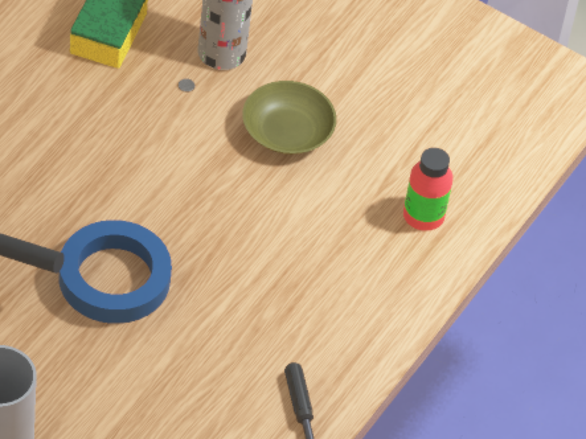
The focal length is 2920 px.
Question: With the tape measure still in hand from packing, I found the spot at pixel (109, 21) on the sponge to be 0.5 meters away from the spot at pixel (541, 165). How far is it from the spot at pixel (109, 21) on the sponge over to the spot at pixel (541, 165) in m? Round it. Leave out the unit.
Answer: 0.5

